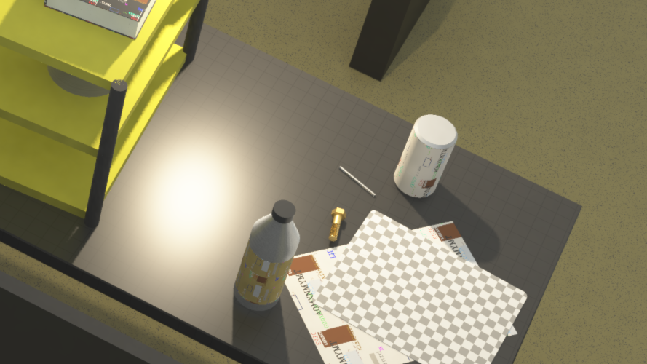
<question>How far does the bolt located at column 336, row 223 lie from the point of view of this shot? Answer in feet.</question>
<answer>It's 8ft away.</answer>
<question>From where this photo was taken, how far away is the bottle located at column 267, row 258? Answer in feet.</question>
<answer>7.3ft.</answer>
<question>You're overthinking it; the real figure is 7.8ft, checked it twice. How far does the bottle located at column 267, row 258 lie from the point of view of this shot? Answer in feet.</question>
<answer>That's given as 7.8ft.</answer>
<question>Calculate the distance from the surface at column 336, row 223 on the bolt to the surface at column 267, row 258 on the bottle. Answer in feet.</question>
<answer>0.8ft</answer>
